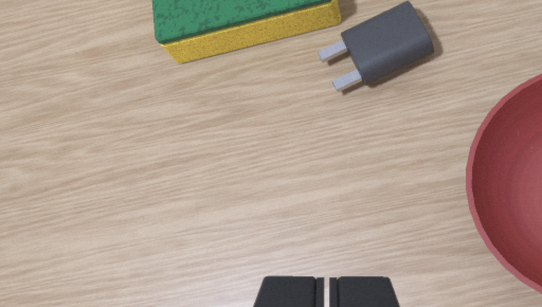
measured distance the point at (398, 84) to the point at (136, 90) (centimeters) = 16.9
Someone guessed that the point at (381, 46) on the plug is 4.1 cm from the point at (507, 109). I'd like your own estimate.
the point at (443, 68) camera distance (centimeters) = 38.6
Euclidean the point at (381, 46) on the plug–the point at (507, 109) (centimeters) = 8.2
